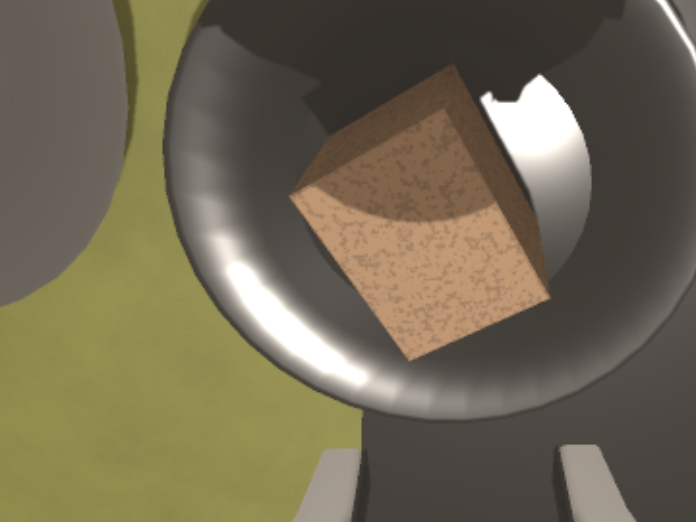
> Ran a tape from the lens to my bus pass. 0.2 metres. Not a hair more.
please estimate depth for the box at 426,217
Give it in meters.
I'd say 0.2 metres.
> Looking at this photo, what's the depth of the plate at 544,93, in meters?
0.24 metres.
